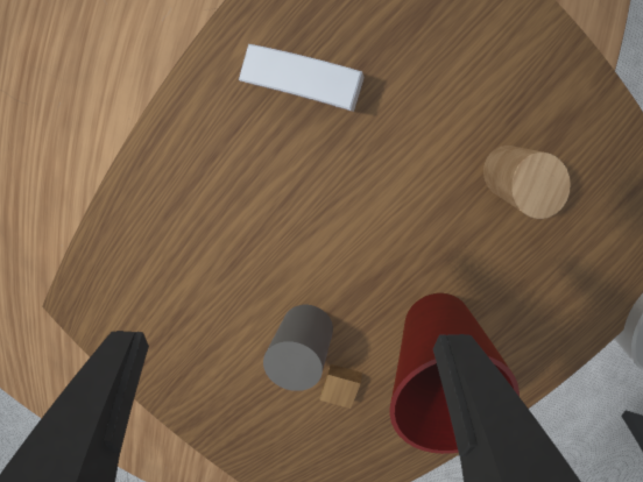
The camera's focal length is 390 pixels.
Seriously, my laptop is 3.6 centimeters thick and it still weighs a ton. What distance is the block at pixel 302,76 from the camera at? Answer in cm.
24.3
